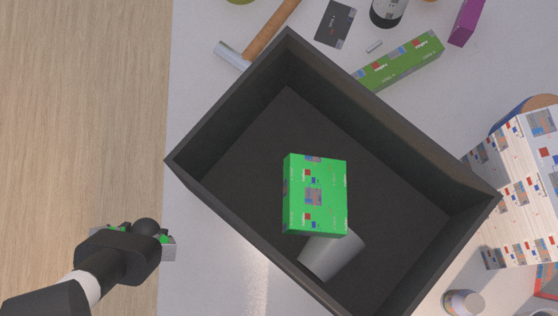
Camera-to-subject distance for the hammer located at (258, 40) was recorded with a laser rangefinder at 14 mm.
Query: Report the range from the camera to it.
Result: Roughly 1068 mm. The 14 mm figure must have the wrong number or unit.
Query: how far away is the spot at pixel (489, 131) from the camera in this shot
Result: About 1046 mm.
